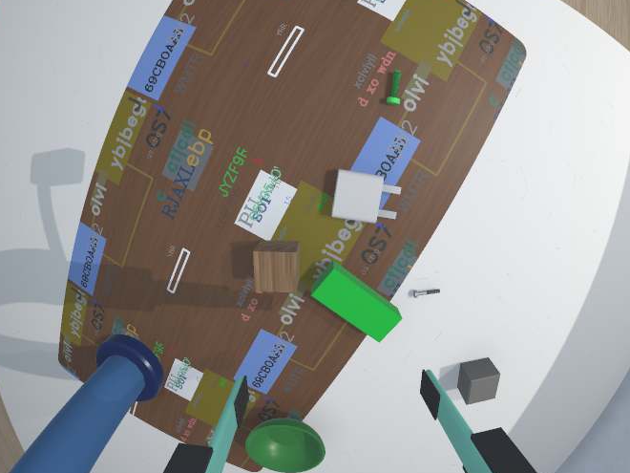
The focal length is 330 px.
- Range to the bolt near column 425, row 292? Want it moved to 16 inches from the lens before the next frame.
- The depth is 12.1 inches.
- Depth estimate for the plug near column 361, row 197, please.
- I'd say 10.9 inches.
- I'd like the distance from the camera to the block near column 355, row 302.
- Somewhere near 11.4 inches.
